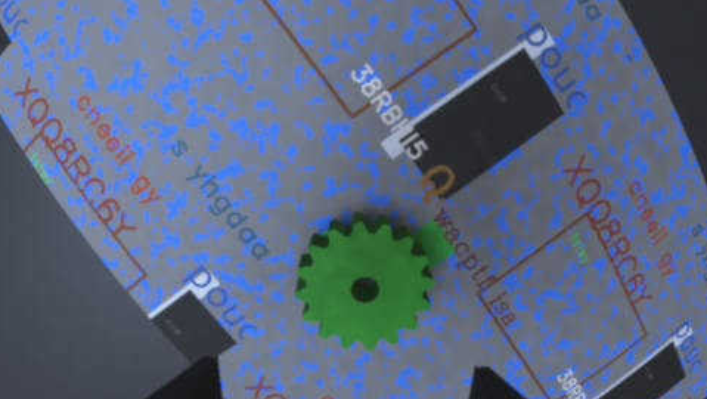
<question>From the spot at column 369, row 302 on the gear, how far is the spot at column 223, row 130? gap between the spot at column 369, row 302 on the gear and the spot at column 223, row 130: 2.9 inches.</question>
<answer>No need to estimate: it's 2.9 inches.</answer>
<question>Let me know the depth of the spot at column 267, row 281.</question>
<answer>That's 6.6 inches.</answer>
